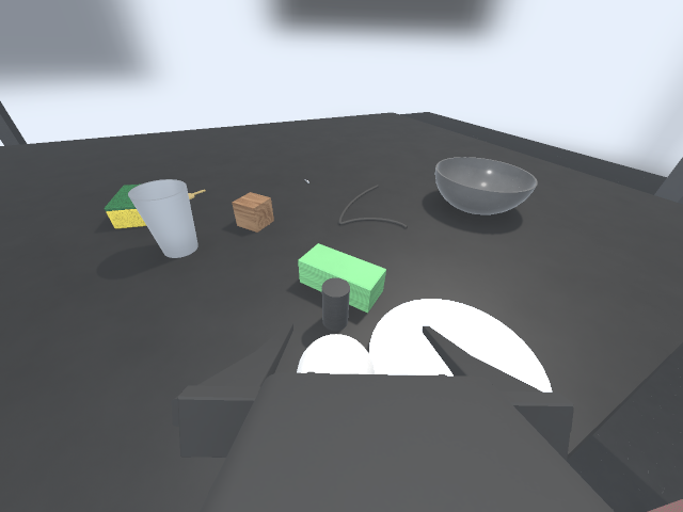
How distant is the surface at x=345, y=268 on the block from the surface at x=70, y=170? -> approximately 757 mm
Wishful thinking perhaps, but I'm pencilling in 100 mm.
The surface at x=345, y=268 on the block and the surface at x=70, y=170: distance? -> approximately 757 mm
